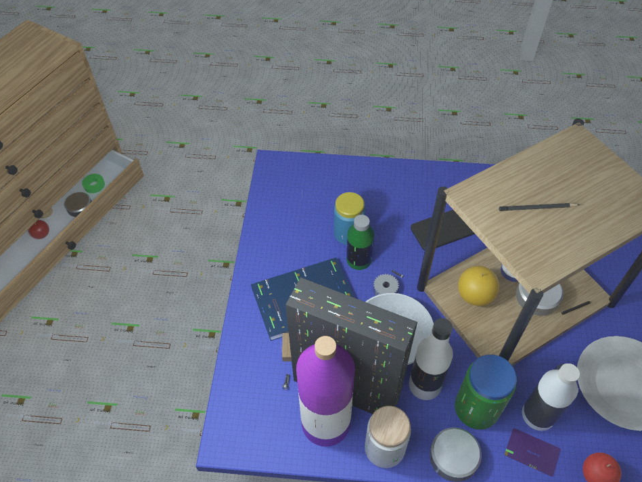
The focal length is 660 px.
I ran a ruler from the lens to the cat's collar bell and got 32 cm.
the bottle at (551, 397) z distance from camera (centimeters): 106.3
